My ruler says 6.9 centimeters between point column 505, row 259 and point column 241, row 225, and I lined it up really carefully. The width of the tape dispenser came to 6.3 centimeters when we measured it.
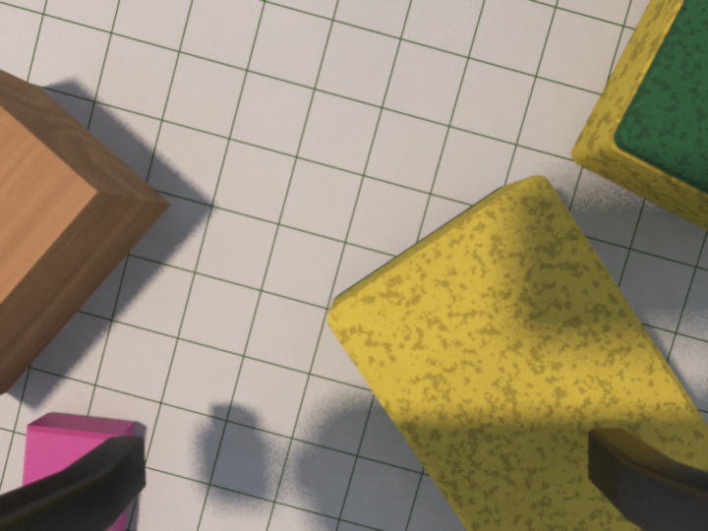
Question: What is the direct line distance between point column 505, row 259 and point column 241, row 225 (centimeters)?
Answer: 6.9 centimeters

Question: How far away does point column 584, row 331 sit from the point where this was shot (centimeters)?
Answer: Approx. 11.7 centimeters

